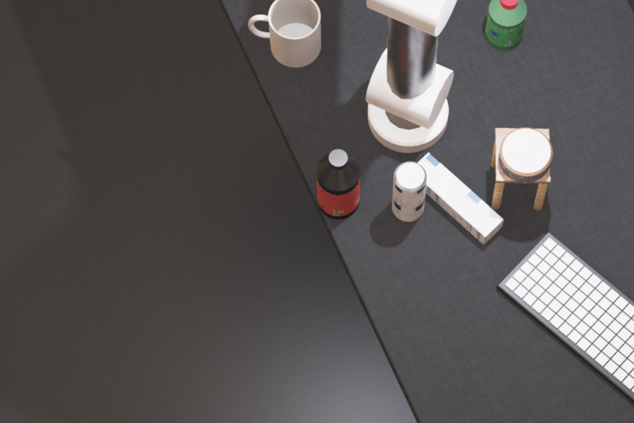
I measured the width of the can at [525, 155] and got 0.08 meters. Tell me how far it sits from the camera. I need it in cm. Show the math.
Actual size = 8.0 cm (from the question)
Endpoints: (499, 149), (551, 160)
Size in the image = √((551 − 499)² + (160 − 149)²) = 53 px
Focal length ≈ 1950 px
Depth = focal length × actual size ÷ size in the image = 1950 × 8.0 ÷ 53 = 294.3 cm
